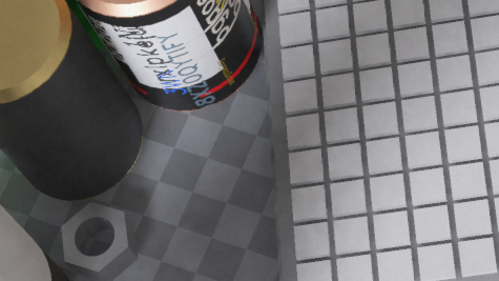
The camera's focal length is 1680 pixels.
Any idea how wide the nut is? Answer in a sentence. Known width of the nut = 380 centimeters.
I think there's been a mix-up: it looks like 3.6 centimeters, not 380 centimeters.

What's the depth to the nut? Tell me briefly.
About 82.5 centimeters.

